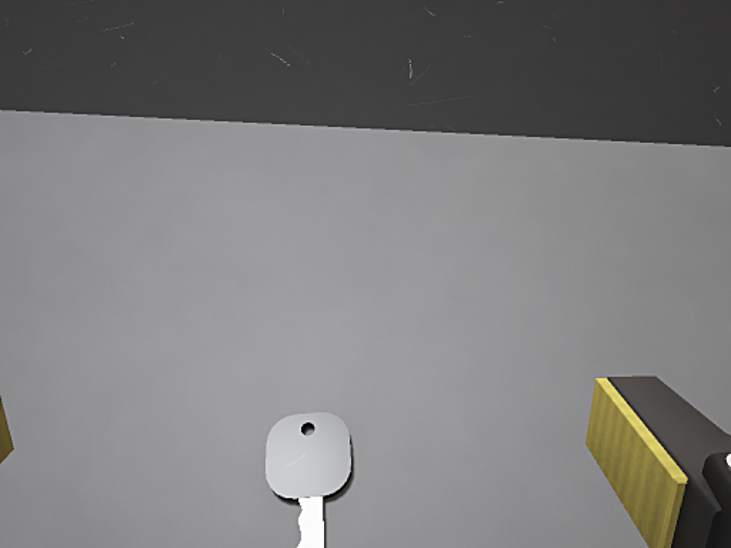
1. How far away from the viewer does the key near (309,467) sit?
Estimated at 0.155 m.
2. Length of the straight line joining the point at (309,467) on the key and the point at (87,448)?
It comes to 0.067 m.
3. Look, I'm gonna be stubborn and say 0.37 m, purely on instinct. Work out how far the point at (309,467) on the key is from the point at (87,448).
Straight line: 0.067 m.
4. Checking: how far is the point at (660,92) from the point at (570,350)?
Around 0.149 m, point to point.
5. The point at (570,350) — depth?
Roughly 0.176 m.
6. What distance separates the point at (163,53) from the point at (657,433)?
0.296 m
